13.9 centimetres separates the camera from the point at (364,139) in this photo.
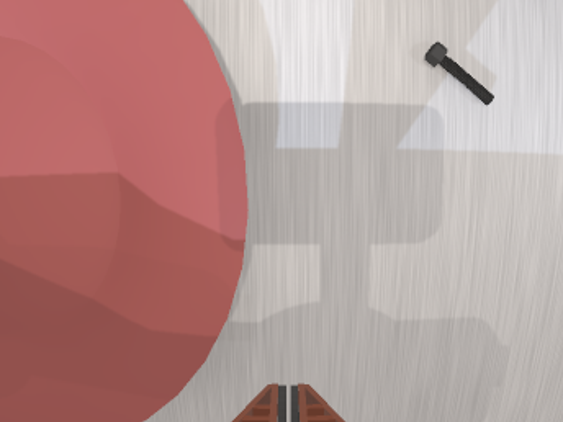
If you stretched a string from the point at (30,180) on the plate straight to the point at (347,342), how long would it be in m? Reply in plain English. I get 0.115 m.
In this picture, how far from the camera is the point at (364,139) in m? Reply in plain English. It's 0.139 m, as stated.
